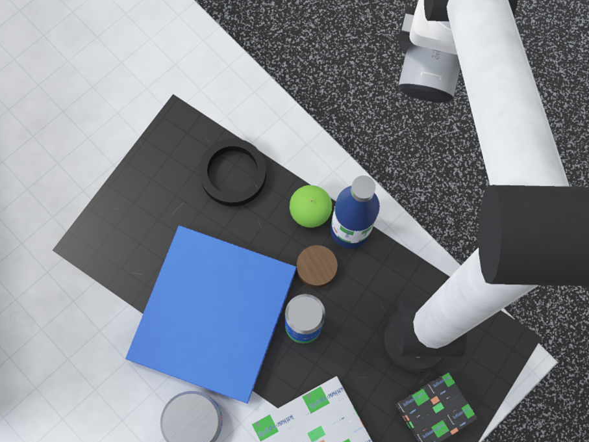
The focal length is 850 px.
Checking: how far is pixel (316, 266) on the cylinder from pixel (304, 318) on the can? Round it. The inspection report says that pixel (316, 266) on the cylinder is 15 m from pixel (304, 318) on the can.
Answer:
About 15 centimeters, going by the photo. Is 15 m a typo?
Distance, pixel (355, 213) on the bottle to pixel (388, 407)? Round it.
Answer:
30 centimeters.
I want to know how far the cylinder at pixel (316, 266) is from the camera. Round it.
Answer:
125 centimeters.
